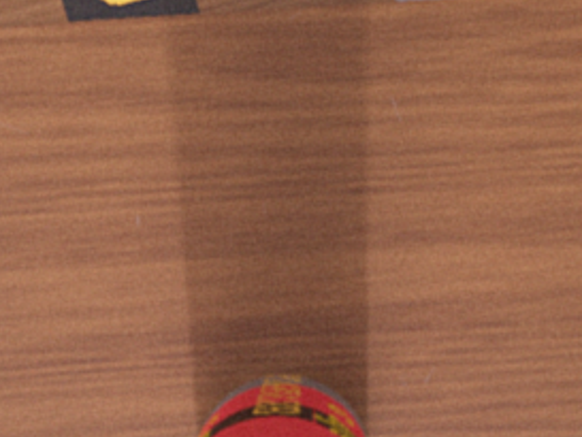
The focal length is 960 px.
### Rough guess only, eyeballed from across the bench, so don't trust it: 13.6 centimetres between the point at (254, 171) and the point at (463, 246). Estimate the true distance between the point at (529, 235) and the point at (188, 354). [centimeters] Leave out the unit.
11.3

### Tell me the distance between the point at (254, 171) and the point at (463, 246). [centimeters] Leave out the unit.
6.9

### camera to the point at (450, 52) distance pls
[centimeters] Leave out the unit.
30

